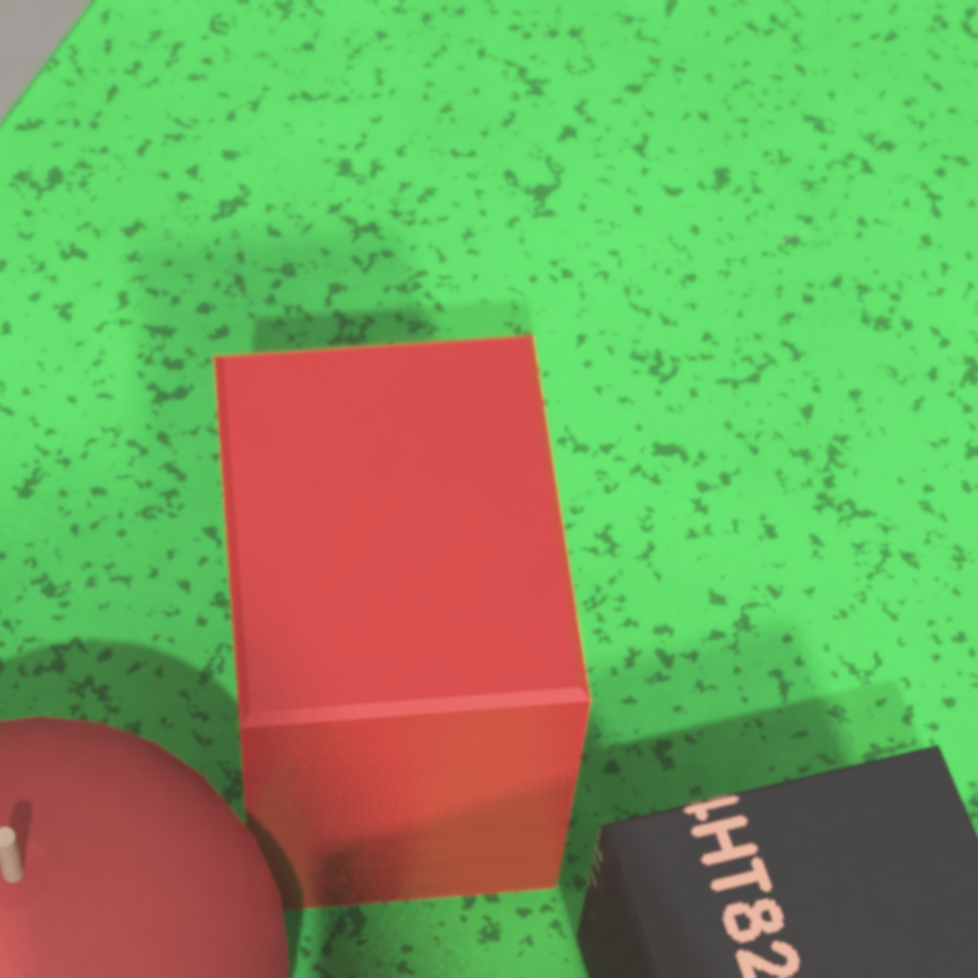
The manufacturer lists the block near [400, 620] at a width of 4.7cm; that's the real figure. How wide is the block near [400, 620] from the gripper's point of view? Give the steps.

Actual span: about 4.7 cm (your figure)
So the width is 4.7 cm.
